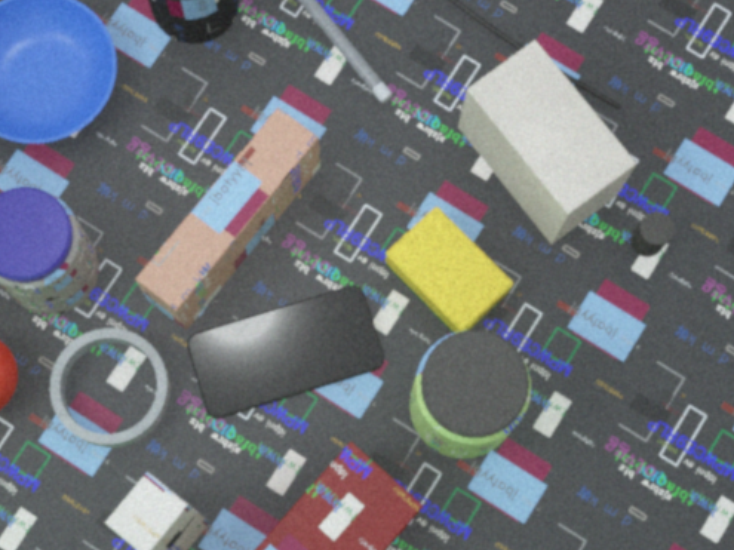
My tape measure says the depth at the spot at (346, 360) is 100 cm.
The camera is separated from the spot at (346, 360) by 100 cm.
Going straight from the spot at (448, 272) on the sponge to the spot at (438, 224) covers 3.1 cm.
